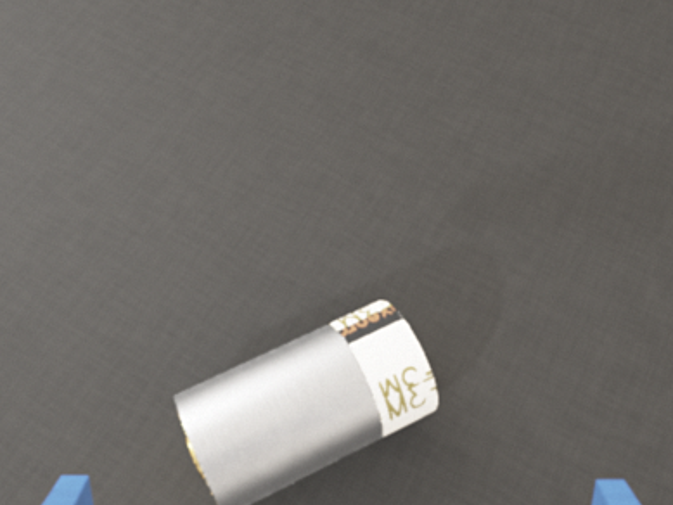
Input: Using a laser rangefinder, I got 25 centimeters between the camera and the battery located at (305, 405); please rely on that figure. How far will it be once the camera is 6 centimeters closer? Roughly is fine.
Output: 19 centimeters
